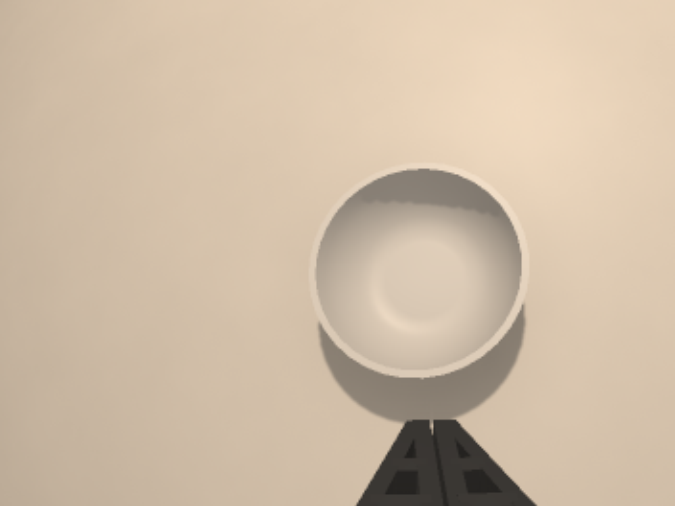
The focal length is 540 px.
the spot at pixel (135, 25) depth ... 35cm
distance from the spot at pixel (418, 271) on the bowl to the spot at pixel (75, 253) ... 21cm
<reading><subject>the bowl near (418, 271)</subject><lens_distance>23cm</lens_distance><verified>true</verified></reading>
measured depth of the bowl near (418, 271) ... 23cm
